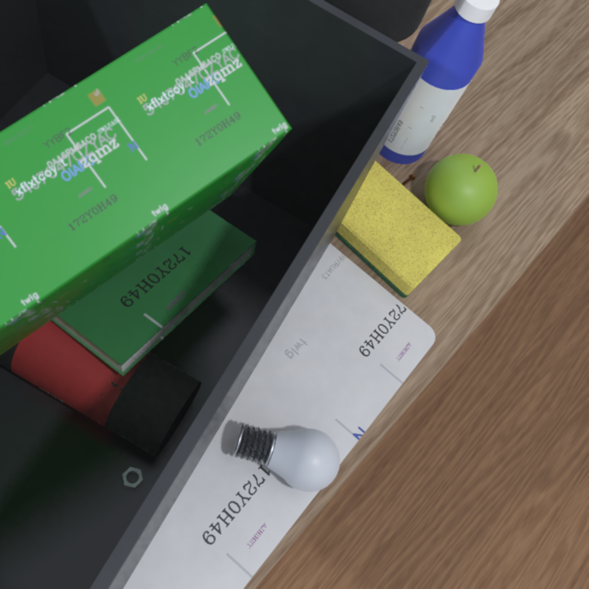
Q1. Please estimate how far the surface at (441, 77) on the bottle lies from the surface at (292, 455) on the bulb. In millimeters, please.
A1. Approx. 319mm.

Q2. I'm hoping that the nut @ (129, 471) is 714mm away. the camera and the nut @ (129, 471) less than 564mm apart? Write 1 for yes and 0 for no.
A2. 1

